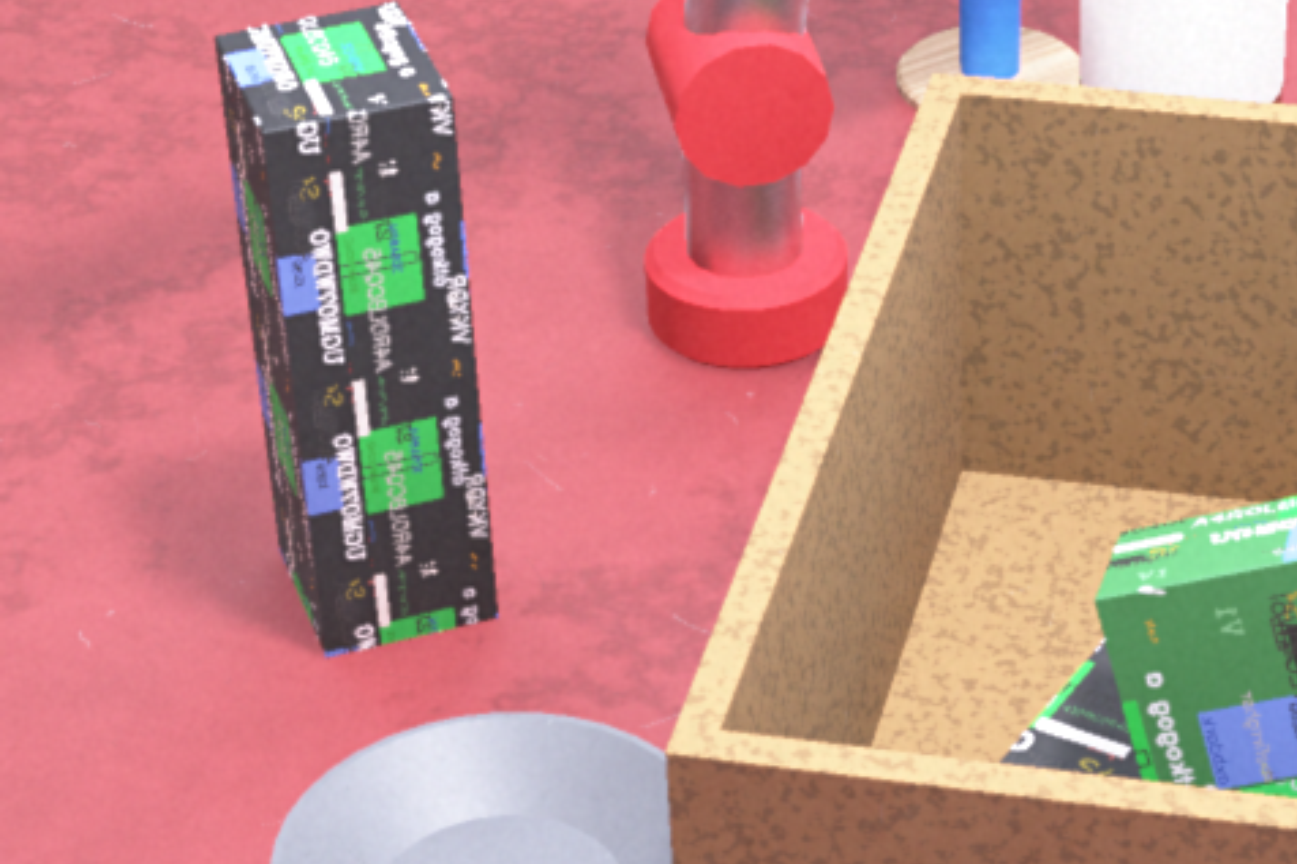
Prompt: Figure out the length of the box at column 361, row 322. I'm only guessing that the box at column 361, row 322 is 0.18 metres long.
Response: close to 0.23 metres

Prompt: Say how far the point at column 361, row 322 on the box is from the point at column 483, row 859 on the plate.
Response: They're about 0.19 metres apart.

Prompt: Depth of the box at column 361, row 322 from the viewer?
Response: Depth: 1.39 metres.

